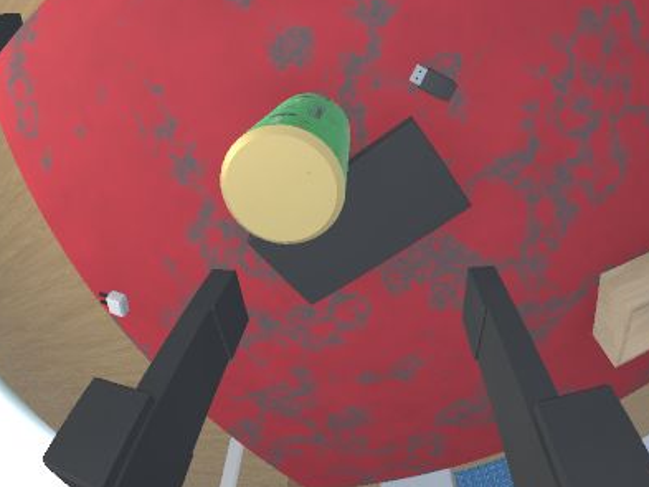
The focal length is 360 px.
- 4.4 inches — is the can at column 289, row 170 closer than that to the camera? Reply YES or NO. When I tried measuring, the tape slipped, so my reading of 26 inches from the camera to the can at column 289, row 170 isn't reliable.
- NO
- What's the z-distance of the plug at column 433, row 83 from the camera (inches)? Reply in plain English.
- 9.6 inches from the camera.
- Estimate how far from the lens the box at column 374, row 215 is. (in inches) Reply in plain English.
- Maybe 11.5 inches.
